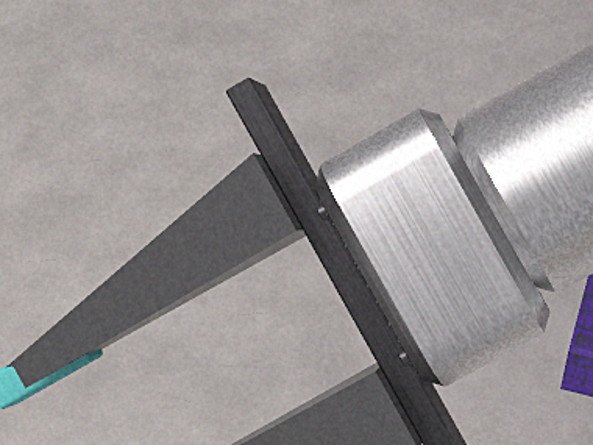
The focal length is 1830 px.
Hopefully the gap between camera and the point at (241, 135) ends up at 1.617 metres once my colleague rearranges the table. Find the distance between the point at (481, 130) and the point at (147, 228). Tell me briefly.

1.399 metres or so.

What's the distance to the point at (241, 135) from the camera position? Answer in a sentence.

The point at (241, 135) sits about 1.847 metres away.

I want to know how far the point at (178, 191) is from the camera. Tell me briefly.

Around 1.789 metres.

